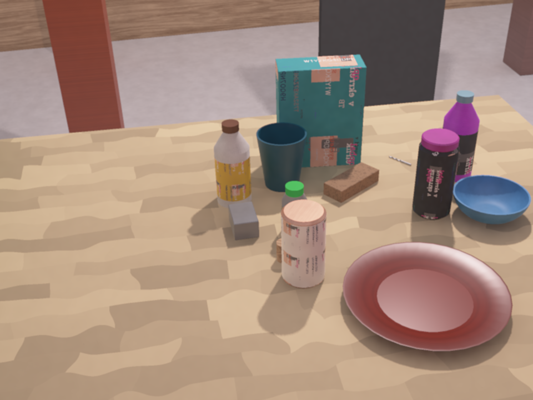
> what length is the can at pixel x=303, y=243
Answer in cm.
13.2 cm
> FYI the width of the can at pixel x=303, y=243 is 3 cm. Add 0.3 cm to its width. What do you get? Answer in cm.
3.3 cm
